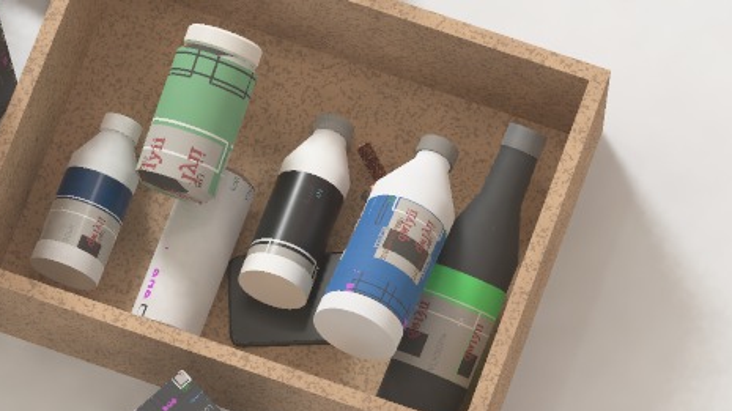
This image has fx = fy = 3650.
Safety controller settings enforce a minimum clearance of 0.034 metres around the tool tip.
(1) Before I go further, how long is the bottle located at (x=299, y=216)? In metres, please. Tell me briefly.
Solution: 0.15 metres, roughly.
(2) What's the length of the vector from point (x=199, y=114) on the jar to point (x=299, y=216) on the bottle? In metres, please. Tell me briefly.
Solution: Around 0.11 metres, point to point.
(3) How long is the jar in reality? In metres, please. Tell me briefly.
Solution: About 0.13 metres, I think.
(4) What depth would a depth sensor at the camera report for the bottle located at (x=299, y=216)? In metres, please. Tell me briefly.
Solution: Roughly 2.67 metres from the viewpoint.
